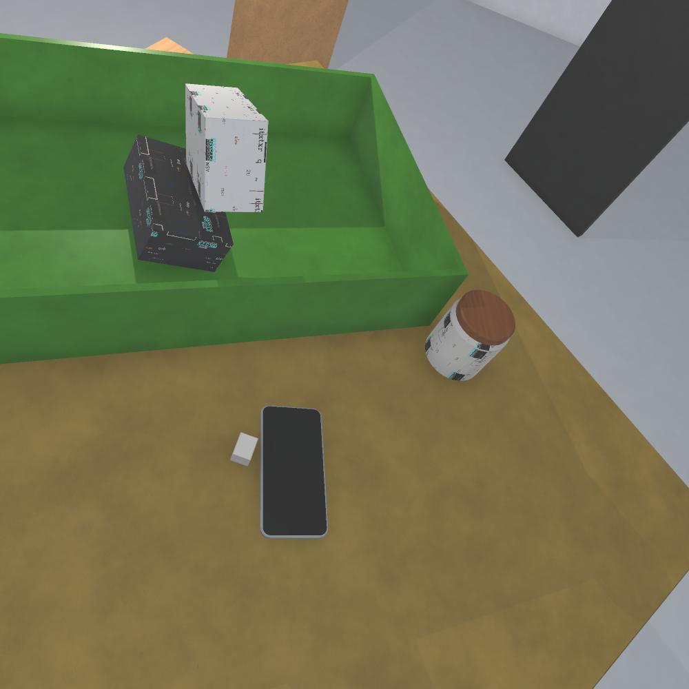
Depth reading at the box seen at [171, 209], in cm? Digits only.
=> 70.1
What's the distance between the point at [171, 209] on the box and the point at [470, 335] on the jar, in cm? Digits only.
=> 39.5
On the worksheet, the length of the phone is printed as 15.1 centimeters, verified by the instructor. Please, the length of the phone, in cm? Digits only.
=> 15.1
